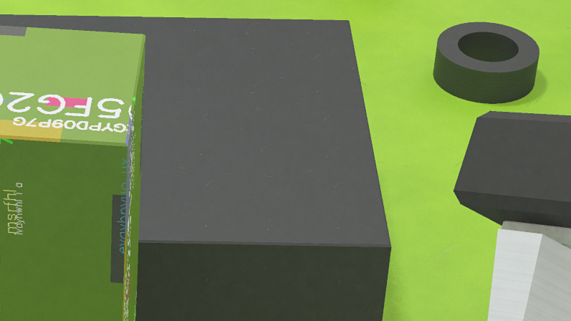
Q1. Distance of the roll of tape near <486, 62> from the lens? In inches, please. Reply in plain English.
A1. The camera sees the roll of tape near <486, 62> at a depth of 41 inches.

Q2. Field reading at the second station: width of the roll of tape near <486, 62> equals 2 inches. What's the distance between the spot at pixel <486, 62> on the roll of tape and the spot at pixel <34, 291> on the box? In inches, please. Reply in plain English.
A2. The distance from the spot at pixel <486, 62> on the roll of tape to the spot at pixel <34, 291> on the box is 17 inches.

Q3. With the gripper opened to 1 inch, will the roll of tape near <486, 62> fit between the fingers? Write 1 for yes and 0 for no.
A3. 0

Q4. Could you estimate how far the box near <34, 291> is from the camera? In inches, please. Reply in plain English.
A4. The box near <34, 291> sits 26 inches from the camera.

